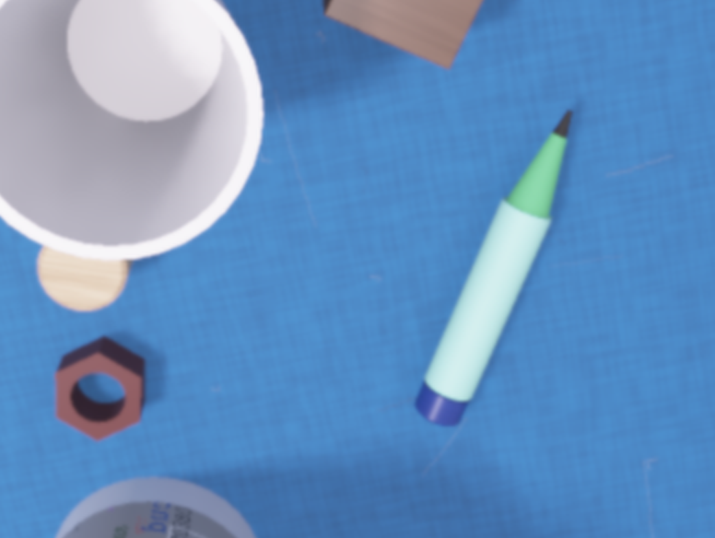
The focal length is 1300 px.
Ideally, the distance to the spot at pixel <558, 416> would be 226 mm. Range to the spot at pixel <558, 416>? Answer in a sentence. The camera is separated from the spot at pixel <558, 416> by 411 mm.
